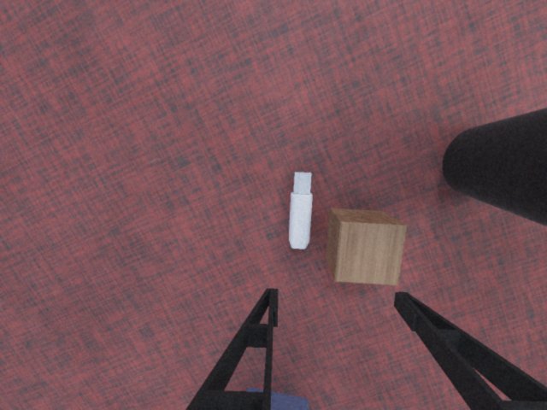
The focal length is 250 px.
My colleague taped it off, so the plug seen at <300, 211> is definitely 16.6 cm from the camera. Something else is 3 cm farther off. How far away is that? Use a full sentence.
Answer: That comes to 19.6 cm.
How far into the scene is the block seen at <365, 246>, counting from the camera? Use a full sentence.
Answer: In camera coordinates, the block seen at <365, 246> has a depth of 14.3 cm.
